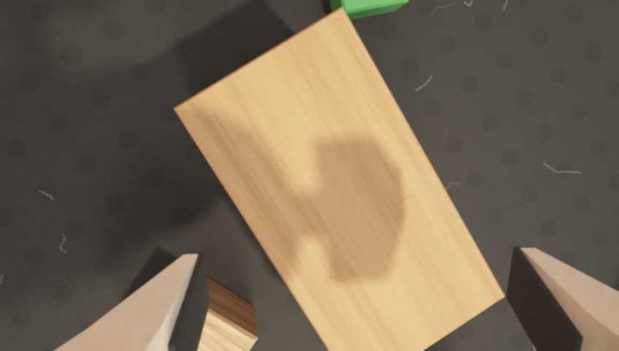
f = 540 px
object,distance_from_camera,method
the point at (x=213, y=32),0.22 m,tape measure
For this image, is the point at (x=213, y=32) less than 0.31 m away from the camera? Yes
